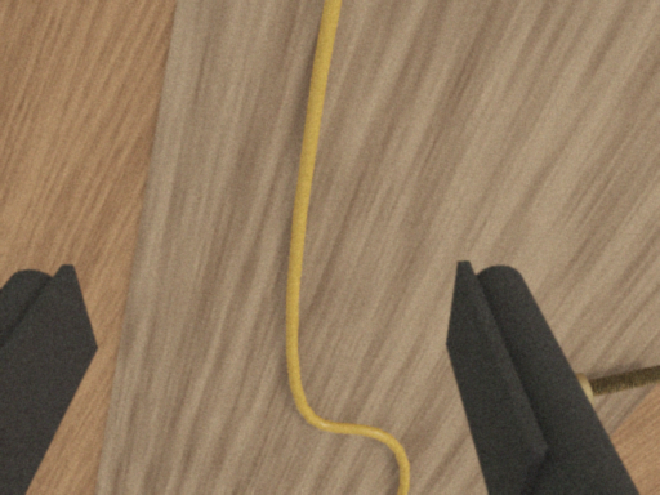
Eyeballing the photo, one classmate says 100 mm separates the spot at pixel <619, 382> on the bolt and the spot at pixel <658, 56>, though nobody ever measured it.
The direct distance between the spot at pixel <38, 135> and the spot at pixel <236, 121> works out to 69 mm.
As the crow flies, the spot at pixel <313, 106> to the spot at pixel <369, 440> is 172 mm.
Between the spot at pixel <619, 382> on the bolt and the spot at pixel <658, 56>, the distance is 138 mm.
